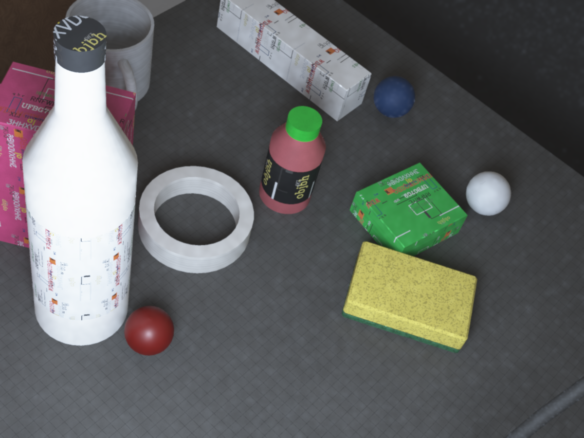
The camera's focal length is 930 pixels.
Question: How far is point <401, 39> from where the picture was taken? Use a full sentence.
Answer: The distance between the lens and point <401, 39> is 129.6 centimetres.

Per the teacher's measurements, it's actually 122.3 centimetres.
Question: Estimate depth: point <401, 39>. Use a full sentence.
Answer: The distance from the camera to point <401, 39> is 122.3 centimetres.

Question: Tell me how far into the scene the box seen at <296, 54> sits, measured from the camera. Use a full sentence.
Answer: The camera sees the box seen at <296, 54> at a depth of 88.4 centimetres.

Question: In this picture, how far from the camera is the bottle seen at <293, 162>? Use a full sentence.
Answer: Along the camera's viewing axis, the bottle seen at <293, 162> is 76.3 centimetres out.

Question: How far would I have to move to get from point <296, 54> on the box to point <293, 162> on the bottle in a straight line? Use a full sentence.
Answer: The direct distance between point <296, 54> on the box and point <293, 162> on the bottle works out to 16.4 centimetres.

